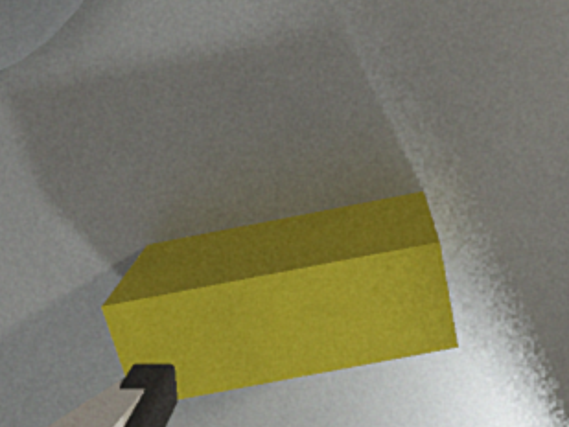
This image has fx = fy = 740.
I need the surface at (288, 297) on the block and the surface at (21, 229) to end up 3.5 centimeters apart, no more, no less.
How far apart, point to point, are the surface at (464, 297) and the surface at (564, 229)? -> about 4.5 centimeters
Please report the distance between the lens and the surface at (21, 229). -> about 28.4 centimeters
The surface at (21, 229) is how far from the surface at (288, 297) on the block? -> about 11.4 centimeters
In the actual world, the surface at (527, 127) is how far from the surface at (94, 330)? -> about 17.8 centimeters
